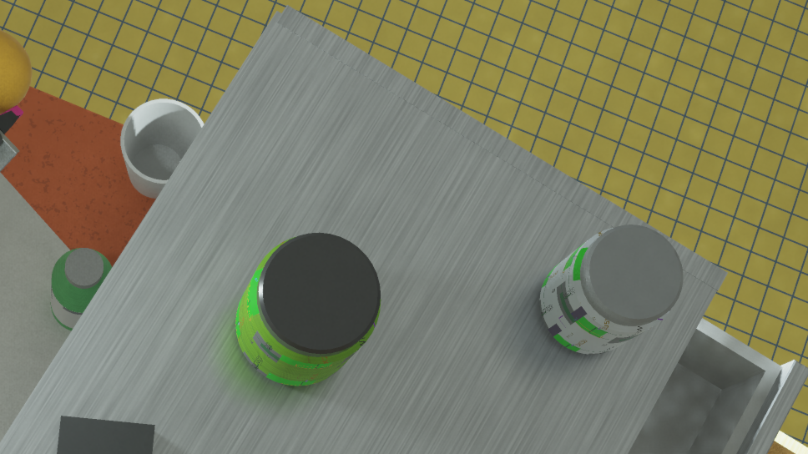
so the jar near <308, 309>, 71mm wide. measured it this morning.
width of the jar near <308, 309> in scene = 71mm
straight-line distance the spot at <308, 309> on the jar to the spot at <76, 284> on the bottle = 496mm
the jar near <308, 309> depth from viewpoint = 1143mm
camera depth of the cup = 1804mm
